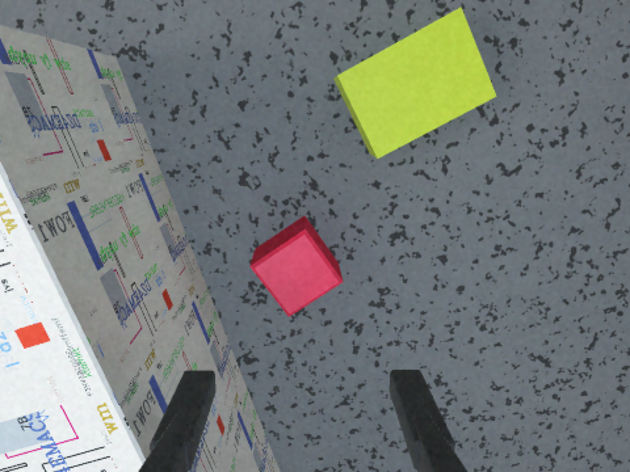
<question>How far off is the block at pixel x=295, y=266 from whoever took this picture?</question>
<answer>173 millimetres</answer>
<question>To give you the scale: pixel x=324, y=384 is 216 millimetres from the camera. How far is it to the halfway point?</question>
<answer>108 millimetres</answer>
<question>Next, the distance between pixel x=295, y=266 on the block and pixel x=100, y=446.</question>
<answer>86 millimetres</answer>
